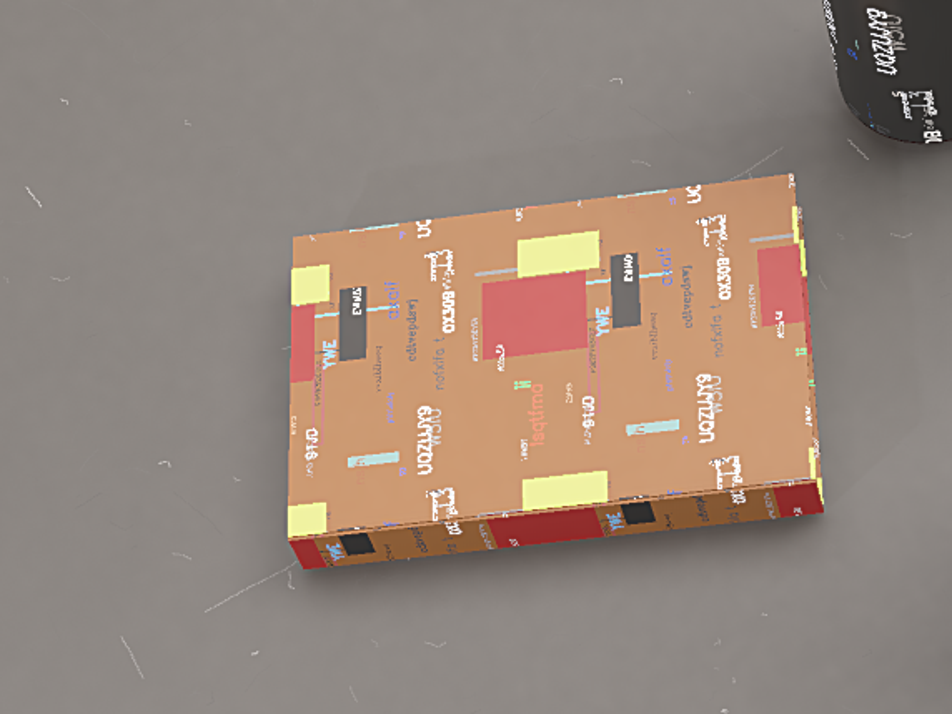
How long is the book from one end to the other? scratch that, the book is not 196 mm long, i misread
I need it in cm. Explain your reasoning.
Distance from the camera ~ 118.1 cm
Edge pixels: (290, 399), (811, 343)
Size in pixels = sqrt((811 - 290)**2 + (399 - 343)**2) = 524 px
Focal length ~ 3480 px
Actual size = distance from the camera * size in pixels / focal length = 118.1 * 524 / 3480 = 17.8 cm
